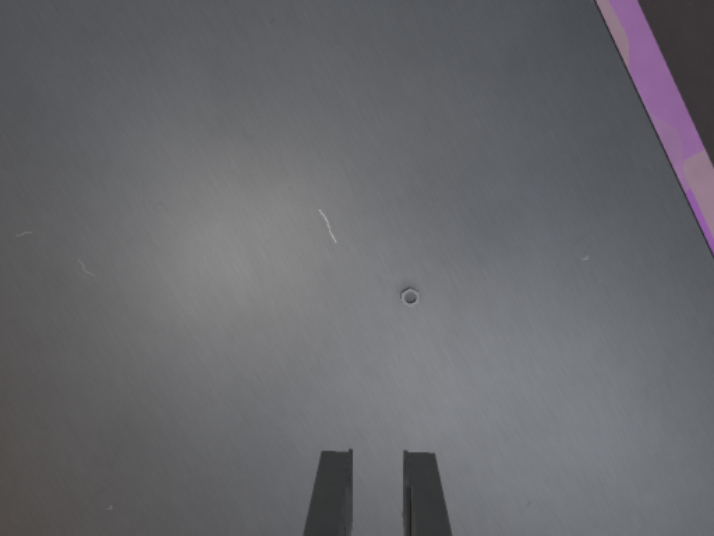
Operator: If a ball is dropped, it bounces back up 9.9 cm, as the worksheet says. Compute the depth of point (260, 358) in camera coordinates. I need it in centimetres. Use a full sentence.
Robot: The camera is separated from point (260, 358) by 36.9 cm.
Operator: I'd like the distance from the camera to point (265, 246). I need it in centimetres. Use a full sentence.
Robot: The scene depth at point (265, 246) is 36 cm.
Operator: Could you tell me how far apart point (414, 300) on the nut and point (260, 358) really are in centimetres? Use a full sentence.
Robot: As the crow flies, point (414, 300) on the nut to point (260, 358) is 9.5 cm.
